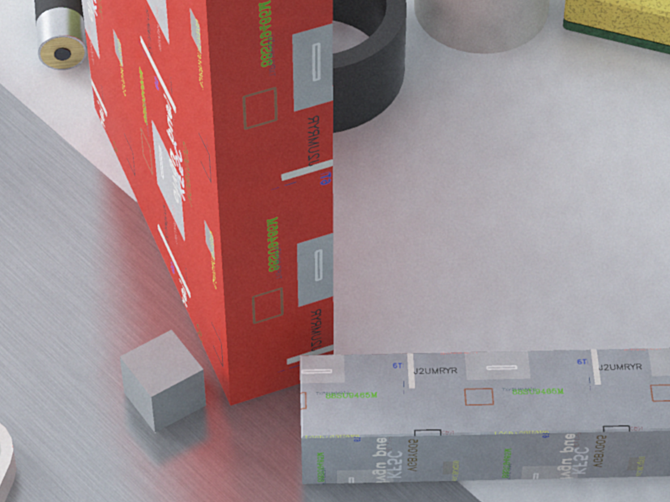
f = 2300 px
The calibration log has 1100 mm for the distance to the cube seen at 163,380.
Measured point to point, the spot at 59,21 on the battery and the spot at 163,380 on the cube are 258 mm apart.
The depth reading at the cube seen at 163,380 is 1100 mm.
